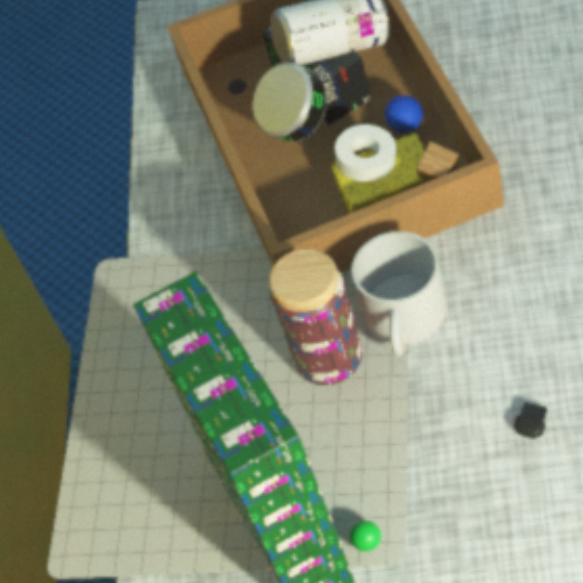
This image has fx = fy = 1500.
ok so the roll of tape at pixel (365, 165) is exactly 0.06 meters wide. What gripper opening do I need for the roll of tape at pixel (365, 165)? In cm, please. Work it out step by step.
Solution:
Physical size: about 6.0 cm (your figure)
No estimate is needed, so the answer is 6.0 cm.
